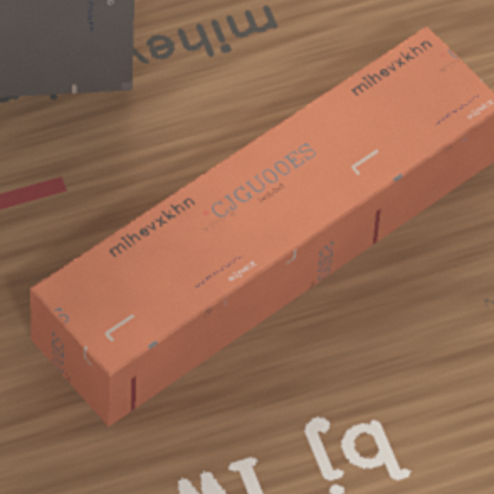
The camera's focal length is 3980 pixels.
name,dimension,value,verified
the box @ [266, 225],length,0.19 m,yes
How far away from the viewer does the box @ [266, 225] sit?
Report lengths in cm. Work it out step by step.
Physical size = 19.0 cm (given)
Endpoints: (56, 366), (476, 78)
Size in the image = sqrt((476 - 56)^2 + (366 - 78)^2) = 509 px
Depth = focal length * physical size / size in the image = 3980 * 19.0 / 509 = 148.6 cm
